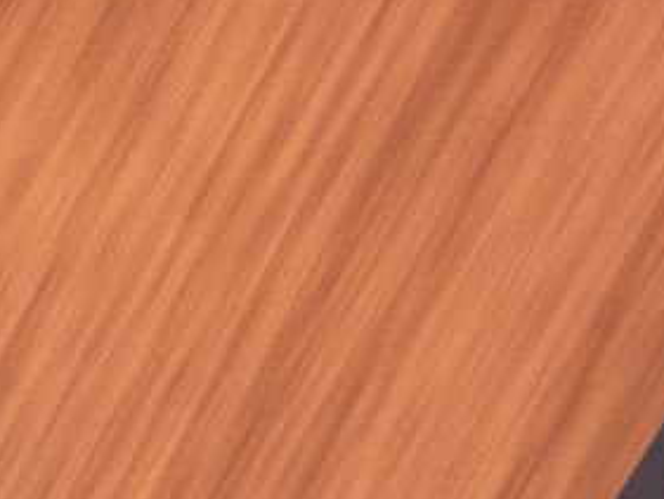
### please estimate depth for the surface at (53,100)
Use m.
0.302 meters

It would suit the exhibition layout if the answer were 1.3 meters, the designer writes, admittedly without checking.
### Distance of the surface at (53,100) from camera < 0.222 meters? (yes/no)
no

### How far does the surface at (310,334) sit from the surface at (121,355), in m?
0.035 meters

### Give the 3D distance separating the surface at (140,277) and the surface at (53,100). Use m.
0.038 meters

